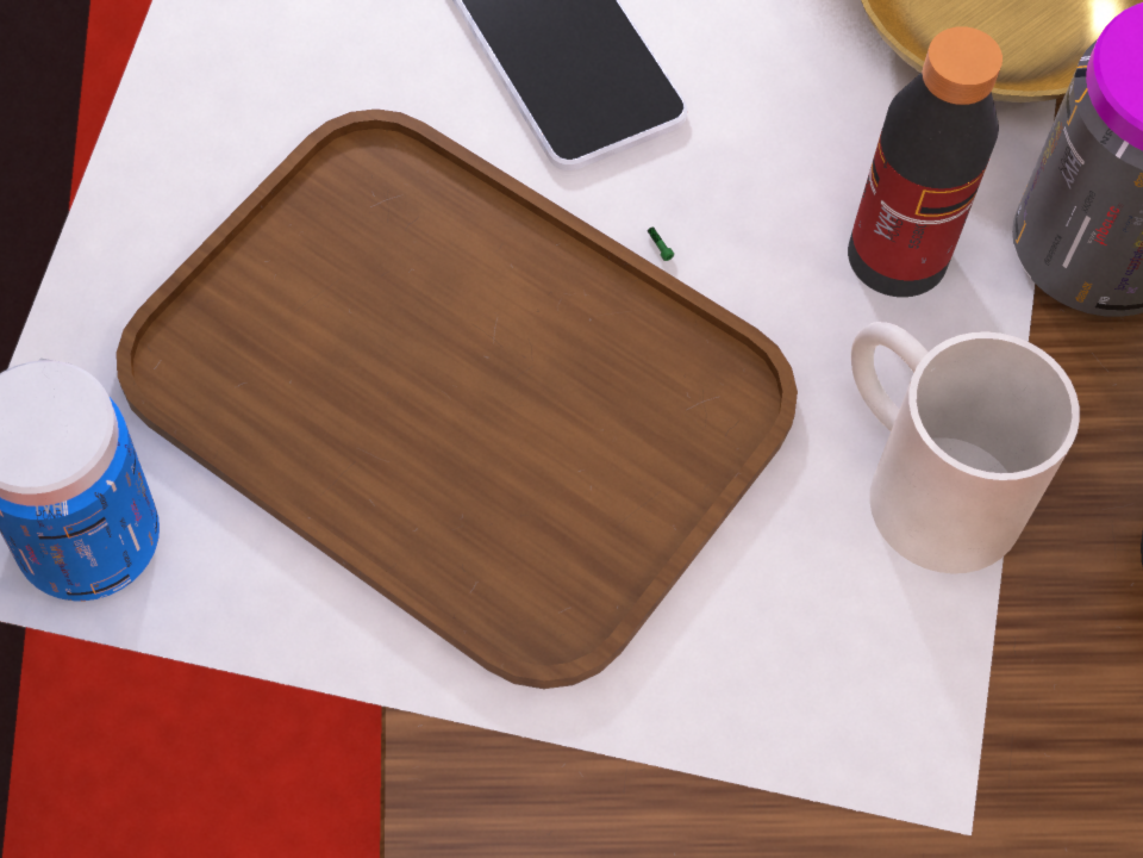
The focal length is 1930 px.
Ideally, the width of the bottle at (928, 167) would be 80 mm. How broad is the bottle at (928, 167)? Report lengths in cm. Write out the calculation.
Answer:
Depth ≈ 83.6 cm
Endpoints: (878, 142), (980, 180)
Size in pixels = √((980 − 878)² + (180 − 142)²) = 109 px
Real size = depth × size in pixels / focal length = 83.6 × 109 / 1930 = 4.7 cm
